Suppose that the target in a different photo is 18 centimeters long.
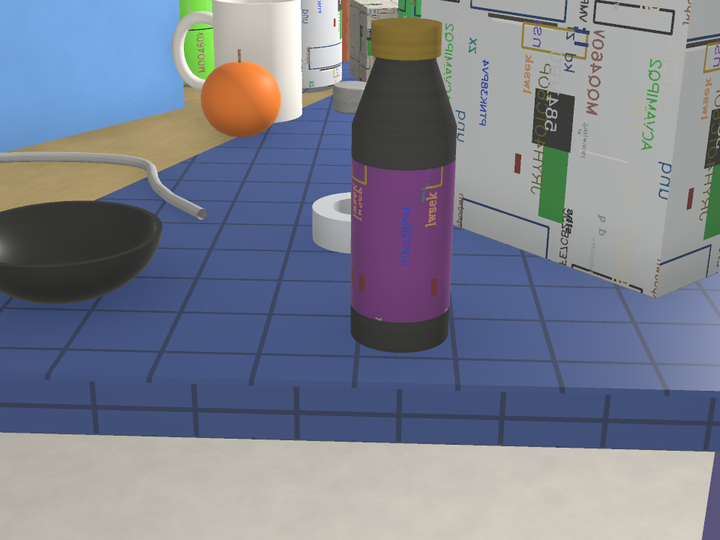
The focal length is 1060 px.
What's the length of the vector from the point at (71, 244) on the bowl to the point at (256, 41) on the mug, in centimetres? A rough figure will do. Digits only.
33
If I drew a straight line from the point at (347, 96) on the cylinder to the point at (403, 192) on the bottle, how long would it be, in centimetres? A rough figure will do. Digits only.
47
